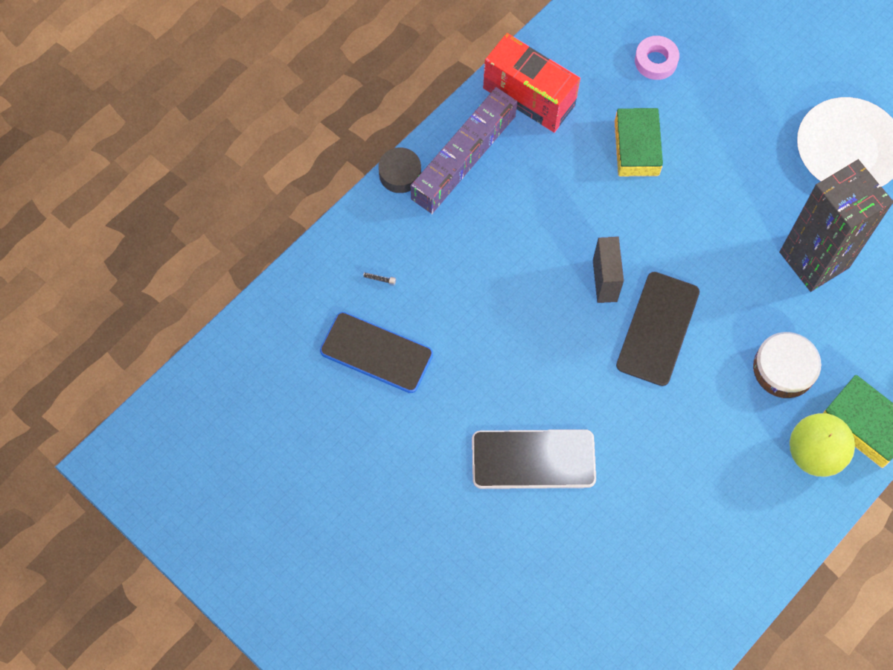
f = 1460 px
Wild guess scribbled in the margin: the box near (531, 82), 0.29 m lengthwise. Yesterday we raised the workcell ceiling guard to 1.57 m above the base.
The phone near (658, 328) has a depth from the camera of 1.98 m.
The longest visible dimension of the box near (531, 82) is 0.14 m.
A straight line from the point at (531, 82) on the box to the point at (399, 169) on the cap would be 0.22 m long.
